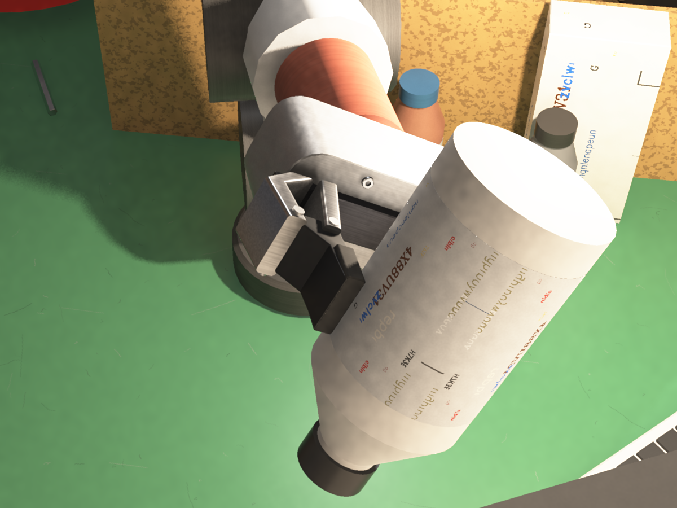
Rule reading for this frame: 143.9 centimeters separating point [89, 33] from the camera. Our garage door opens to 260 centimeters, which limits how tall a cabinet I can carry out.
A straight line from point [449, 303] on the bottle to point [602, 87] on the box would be 67.3 centimeters long.
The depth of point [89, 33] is 143.9 centimeters.
